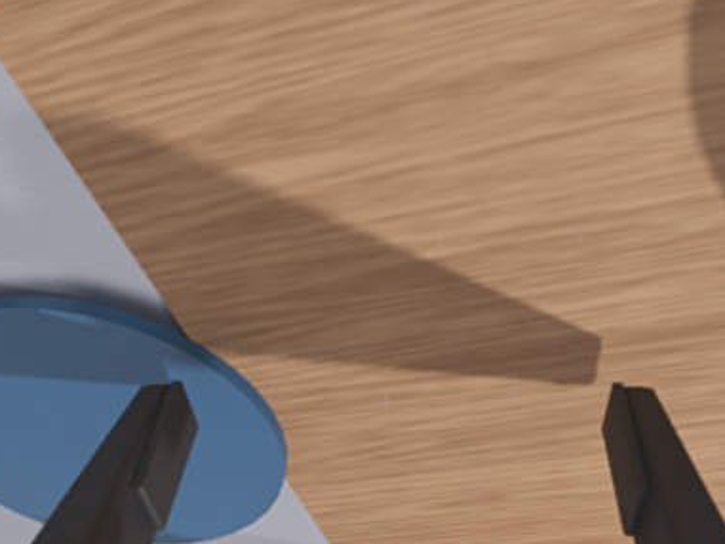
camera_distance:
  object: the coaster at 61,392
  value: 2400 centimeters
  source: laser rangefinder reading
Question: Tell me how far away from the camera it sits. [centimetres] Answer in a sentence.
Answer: I think there's been a mix-up: it looks like 16.7 centimeters, not 2400 centimeters.

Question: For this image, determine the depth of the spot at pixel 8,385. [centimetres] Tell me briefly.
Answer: Looks like 16.7 centimeters.

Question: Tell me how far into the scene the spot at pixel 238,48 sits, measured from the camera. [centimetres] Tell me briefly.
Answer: About 11.1 centimeters.

